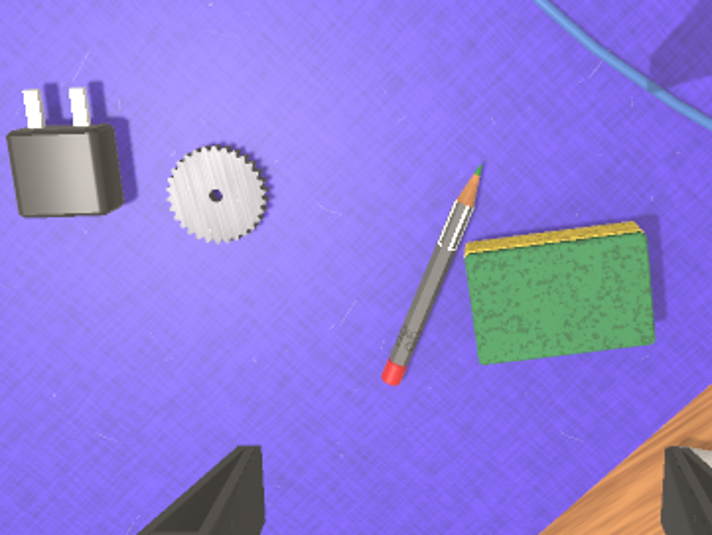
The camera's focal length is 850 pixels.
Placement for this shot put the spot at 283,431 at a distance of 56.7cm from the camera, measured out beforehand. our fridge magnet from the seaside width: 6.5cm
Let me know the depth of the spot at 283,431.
56.7cm
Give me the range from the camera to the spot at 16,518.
about 60.9cm
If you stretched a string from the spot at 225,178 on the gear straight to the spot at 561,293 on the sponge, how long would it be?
about 20.9cm
